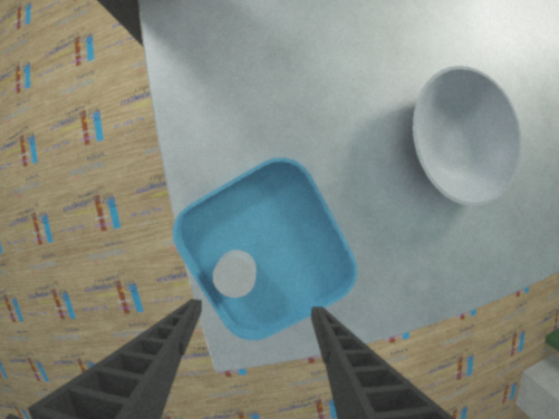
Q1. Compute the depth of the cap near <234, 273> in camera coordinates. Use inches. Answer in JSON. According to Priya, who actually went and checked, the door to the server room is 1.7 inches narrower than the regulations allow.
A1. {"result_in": 9}

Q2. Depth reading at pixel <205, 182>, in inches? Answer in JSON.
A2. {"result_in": 10}

